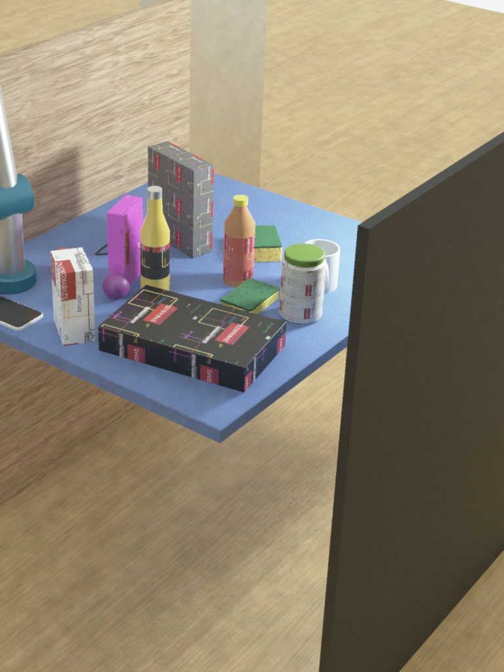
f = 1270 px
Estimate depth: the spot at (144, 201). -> 302 centimetres
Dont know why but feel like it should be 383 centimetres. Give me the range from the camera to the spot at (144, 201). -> 302 centimetres
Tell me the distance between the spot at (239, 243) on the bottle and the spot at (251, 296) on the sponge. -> 12 centimetres
